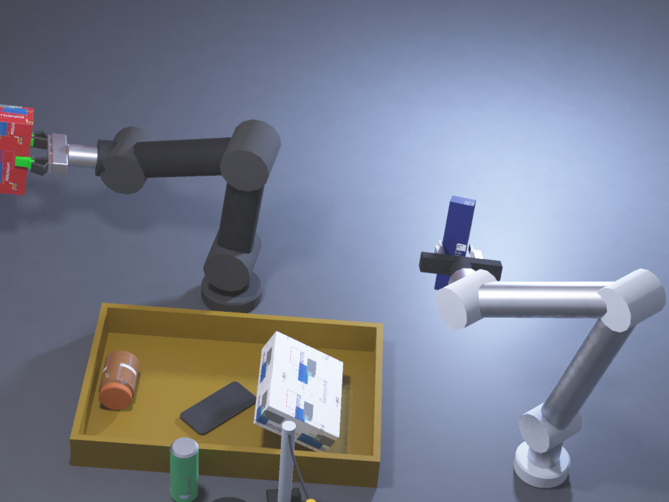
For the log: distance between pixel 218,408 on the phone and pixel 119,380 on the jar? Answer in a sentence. Taking depth into account, pixel 218,408 on the phone and pixel 119,380 on the jar are 0.21m apart.
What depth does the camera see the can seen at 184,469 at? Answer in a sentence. The can seen at 184,469 is at a depth of 2.91m.
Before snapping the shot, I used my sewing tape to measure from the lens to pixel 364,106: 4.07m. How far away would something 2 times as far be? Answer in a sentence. It works out to 8.14m.
